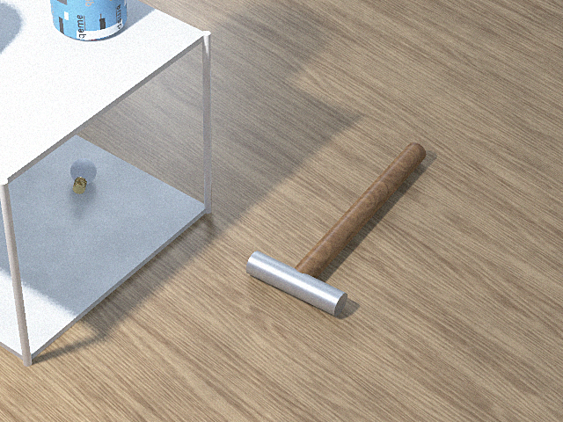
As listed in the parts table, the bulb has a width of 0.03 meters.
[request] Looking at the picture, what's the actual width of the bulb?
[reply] I'll go with the given 0.03 meters.
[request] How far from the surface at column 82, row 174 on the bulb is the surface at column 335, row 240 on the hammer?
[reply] I get 0.34 meters.
